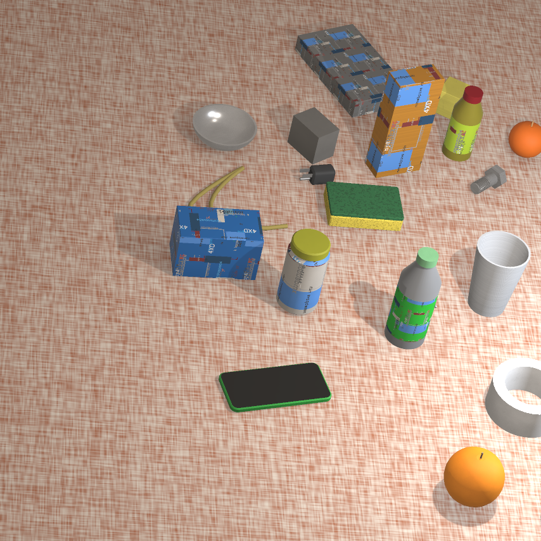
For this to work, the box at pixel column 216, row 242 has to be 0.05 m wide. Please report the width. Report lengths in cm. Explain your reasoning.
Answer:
Depth ≈ 323.2 cm
Opposite edges: (170, 240), (262, 245)
Apparent span = √((262 - 170)² + (245 - 240)²) = 92 px
Focal length ≈ 2250 px
True span = depth · apparent span / focal length = 323.2 · 92 / 2250 = 13.2 cm
